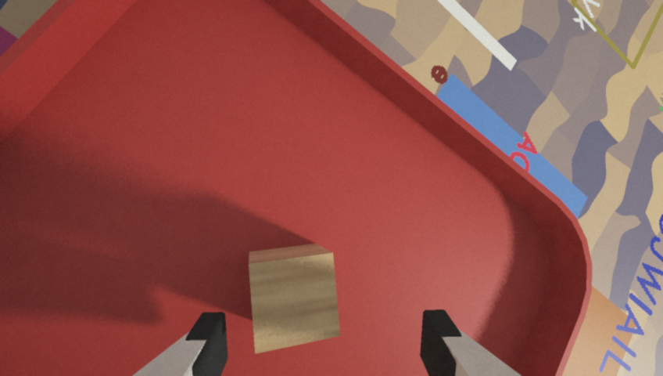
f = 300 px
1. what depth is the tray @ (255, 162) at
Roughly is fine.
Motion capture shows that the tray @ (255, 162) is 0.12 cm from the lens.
It looks closer to 13 cm, so I'd double-check that 0.12 cm.
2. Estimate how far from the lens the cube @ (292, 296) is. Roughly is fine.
10 cm
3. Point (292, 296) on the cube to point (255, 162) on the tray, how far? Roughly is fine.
6 cm
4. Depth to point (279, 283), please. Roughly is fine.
10 cm
